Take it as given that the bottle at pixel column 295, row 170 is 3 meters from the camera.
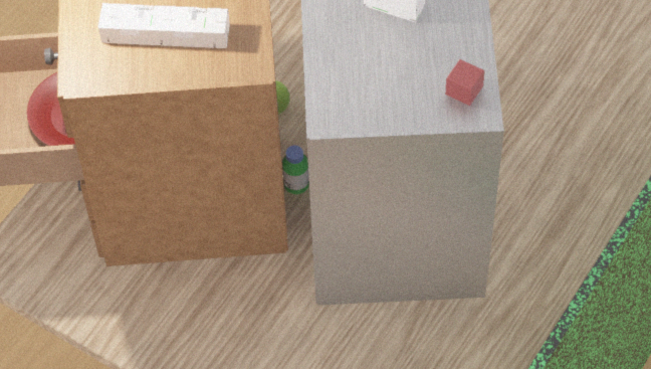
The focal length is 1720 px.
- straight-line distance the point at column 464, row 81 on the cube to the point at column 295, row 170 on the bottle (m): 0.6
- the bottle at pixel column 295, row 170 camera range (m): 3
